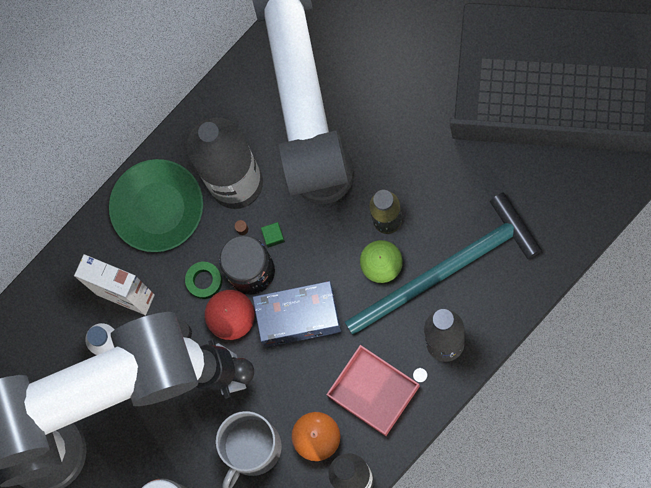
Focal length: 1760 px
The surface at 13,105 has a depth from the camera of 12.3 feet.
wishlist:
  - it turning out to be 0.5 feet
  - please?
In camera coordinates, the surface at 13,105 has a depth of 12.3 feet.
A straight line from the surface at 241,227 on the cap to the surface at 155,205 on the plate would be 0.5 feet long.
